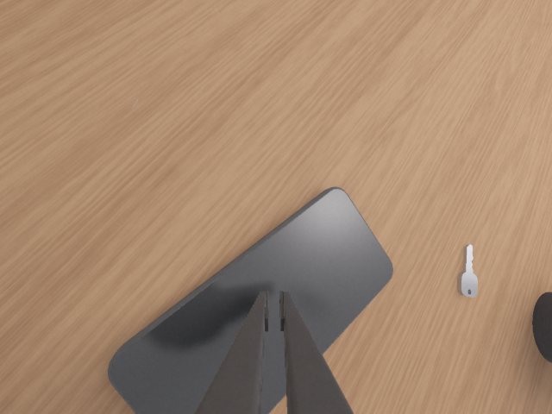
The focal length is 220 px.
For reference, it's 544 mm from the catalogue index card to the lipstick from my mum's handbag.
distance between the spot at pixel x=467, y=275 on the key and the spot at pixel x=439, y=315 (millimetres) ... 42
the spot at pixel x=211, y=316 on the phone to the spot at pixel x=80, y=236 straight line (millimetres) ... 75
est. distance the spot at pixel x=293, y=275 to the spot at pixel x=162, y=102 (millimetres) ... 125
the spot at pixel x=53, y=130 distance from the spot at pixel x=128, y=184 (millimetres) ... 42
